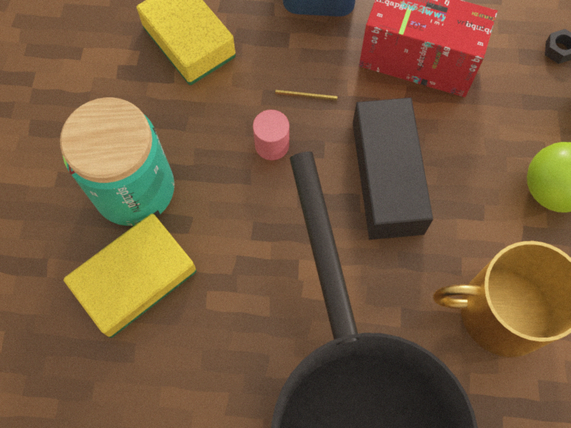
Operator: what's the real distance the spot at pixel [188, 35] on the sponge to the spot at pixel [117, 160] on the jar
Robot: 21.3cm or so.
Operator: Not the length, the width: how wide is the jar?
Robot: Close to 8.4cm.
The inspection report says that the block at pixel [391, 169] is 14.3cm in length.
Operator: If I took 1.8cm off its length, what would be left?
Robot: That comes to 12.5cm.
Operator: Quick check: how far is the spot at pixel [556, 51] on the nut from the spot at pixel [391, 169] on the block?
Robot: 25.7cm
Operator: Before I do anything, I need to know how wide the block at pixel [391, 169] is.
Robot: 6.4cm
